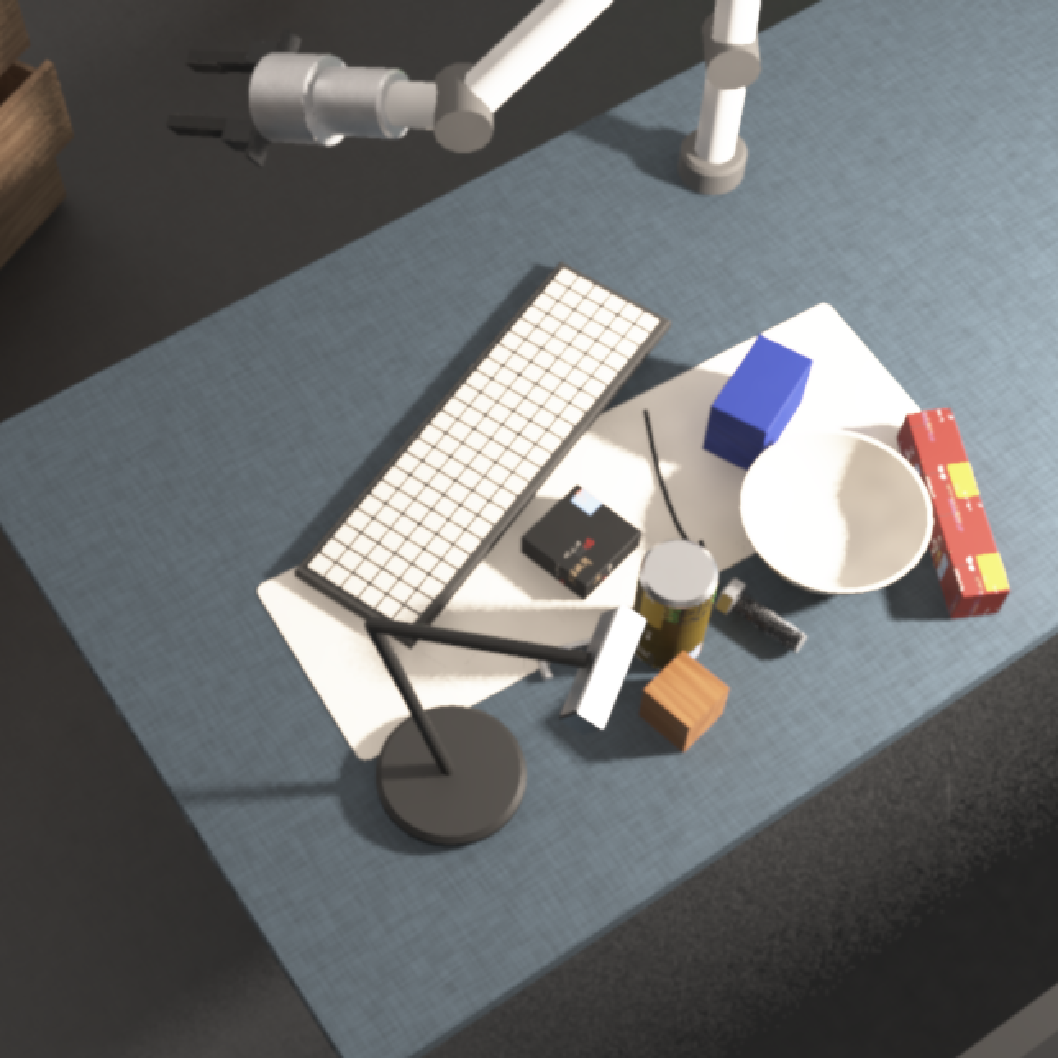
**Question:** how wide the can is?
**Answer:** 6 cm.

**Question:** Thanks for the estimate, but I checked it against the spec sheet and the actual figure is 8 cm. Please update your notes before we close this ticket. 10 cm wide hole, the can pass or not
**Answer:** Yes.

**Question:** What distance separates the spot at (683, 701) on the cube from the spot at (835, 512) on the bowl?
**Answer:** 34 cm.

